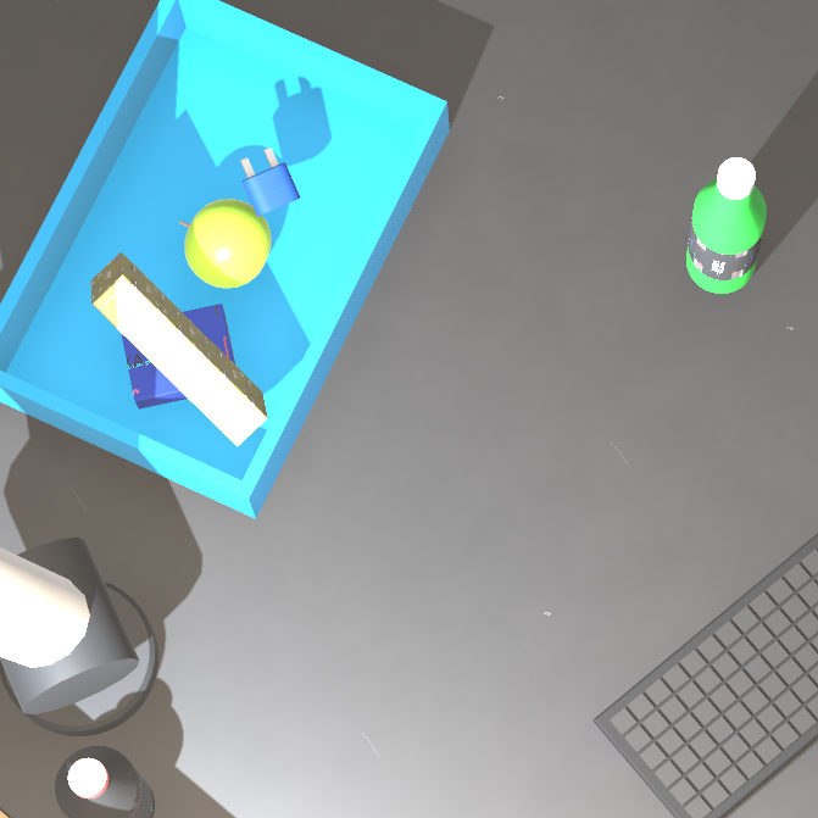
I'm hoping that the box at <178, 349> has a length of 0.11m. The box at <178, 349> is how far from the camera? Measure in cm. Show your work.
True size: about 17.8 cm
Endpoints: (101, 272), (256, 427)
Apparent size = sqrt((256 - 101)^2 + (427 - 272)^2) = 219 px
Focal length: about 3310 px
Distance = focal length * true size / apparent size = 3310 * 17.8 / 219 = 269.0 cm
